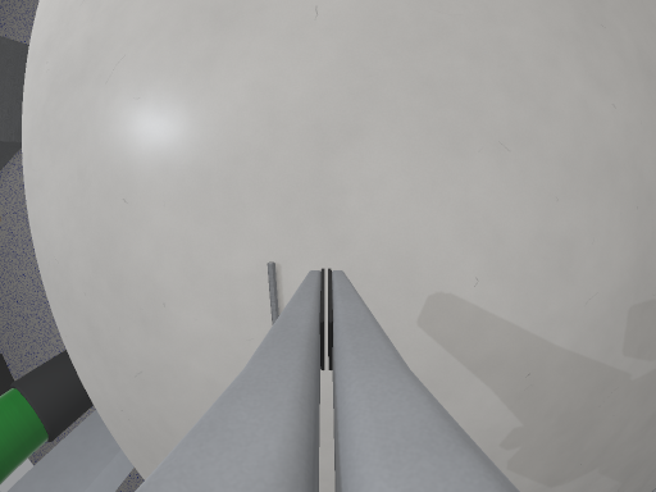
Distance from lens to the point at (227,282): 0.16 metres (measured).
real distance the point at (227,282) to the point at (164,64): 0.141 metres
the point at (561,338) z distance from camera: 0.147 metres
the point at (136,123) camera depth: 0.149 metres
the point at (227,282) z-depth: 0.16 metres
